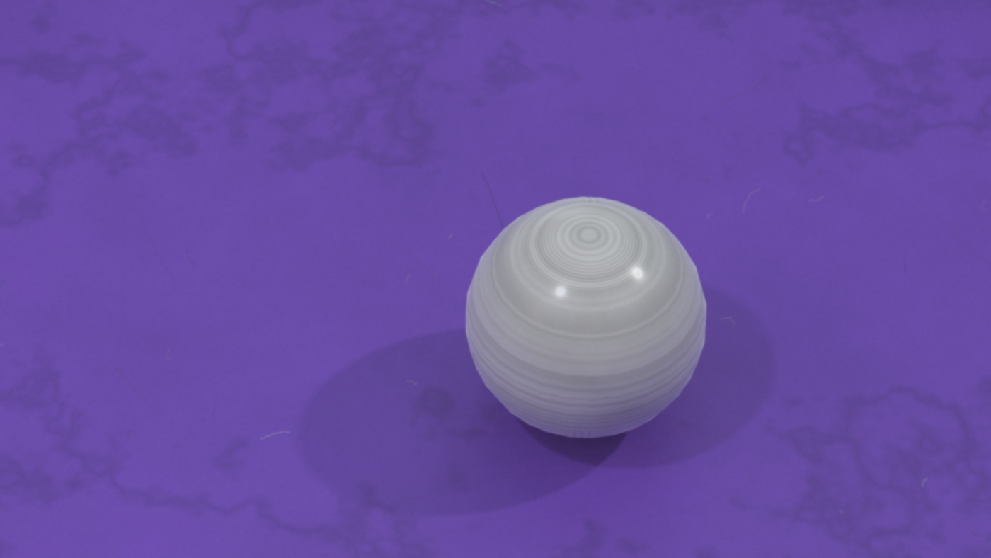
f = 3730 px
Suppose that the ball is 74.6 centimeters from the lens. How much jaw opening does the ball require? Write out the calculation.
Distance = 74.6 cm, as given
Edge pixels: (466, 311), (705, 323)
Size in pixels = √((705 − 466)² + (323 − 311)²) = 239 px
Physical size = distance × size in pixels / focal length = 74.6 × 239 / 3730 = 4.8 cm
